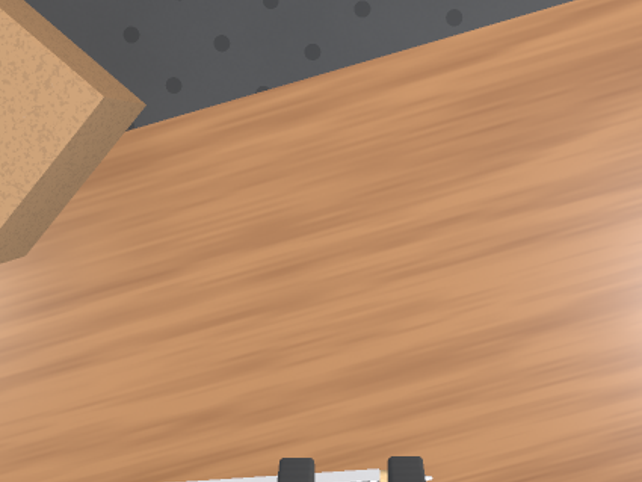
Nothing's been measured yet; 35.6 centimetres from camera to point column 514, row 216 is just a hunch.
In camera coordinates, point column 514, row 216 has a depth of 19.9 centimetres.
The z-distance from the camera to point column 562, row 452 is 20.6 centimetres.
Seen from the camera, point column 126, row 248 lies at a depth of 20.6 centimetres.
